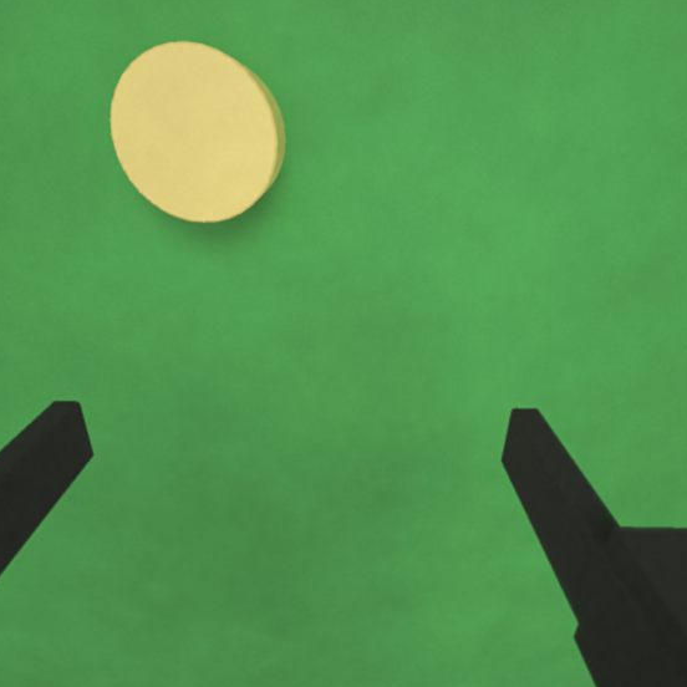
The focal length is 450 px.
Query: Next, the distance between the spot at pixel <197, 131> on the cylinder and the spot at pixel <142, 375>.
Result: 10.9 centimetres
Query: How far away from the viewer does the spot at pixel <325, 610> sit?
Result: 26.7 centimetres
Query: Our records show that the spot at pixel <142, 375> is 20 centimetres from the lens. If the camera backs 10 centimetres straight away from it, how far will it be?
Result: 30 centimetres
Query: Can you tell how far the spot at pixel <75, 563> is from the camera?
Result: 25.2 centimetres
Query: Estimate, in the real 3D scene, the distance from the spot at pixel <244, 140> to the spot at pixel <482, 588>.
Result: 26.8 centimetres
